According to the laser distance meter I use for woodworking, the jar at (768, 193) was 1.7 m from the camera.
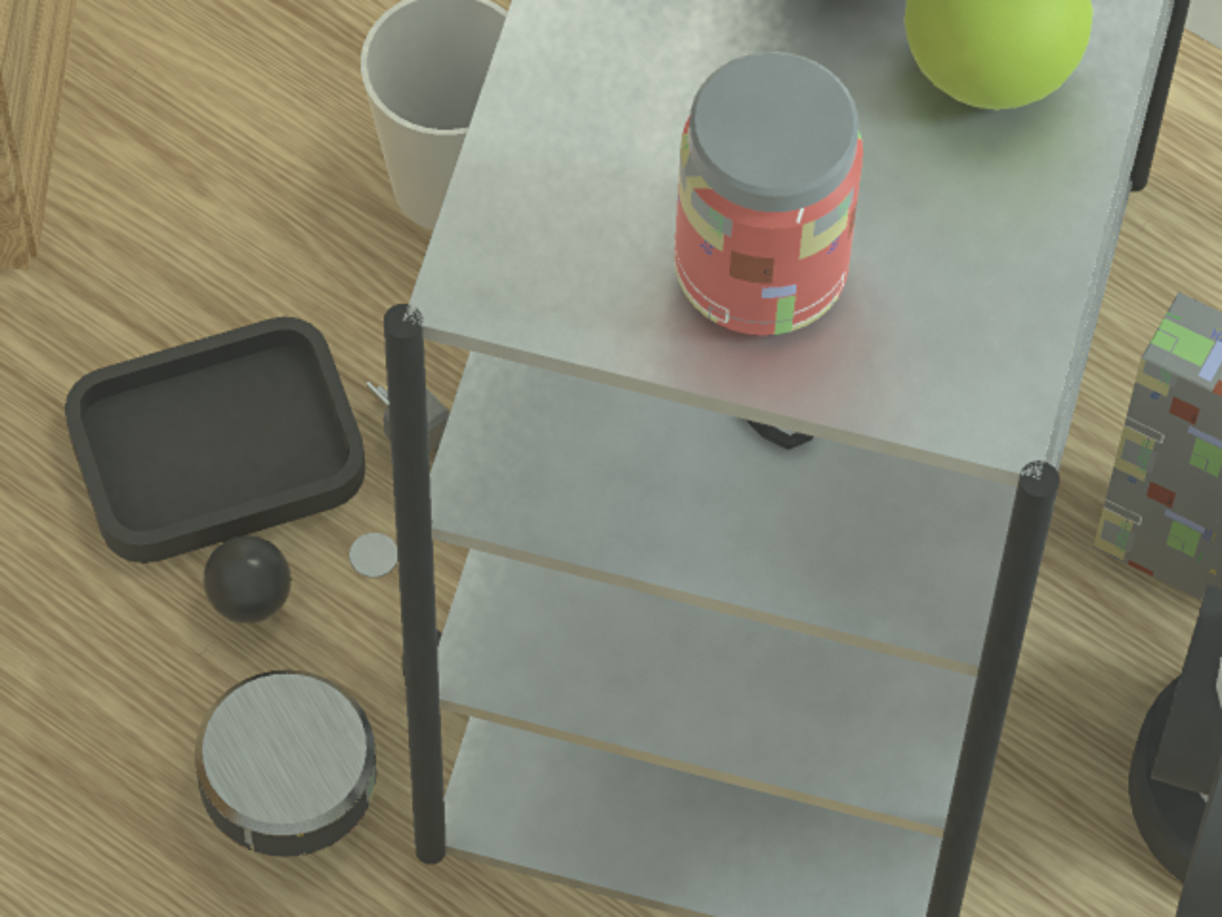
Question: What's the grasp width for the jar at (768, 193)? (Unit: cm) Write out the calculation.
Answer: Depth = 170.0 cm (as stated)
Endpoints: (677, 187), (857, 198)
Size in the image = sqrt((857 - 677)**2 + (198 - 187)**2) = 180 px
Focal length ~ 4420 px
Actual size = depth * size in the image / focal length = 170.0 * 180 / 4420 = 6.9 cm
